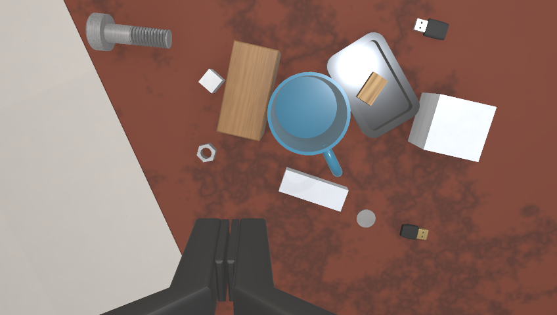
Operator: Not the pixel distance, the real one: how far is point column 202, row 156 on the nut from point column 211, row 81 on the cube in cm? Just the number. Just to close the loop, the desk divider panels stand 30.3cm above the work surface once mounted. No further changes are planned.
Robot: 8.7
